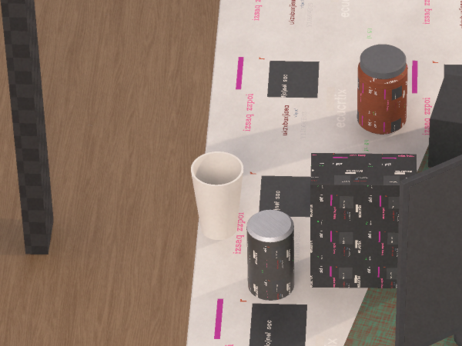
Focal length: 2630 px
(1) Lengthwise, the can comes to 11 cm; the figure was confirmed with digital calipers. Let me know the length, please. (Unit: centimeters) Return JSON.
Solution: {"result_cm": 11}
